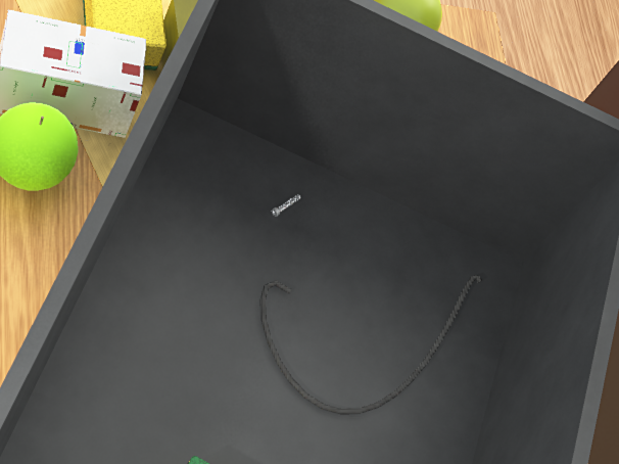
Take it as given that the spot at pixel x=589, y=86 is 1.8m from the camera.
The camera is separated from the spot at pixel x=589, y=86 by 1.8m.
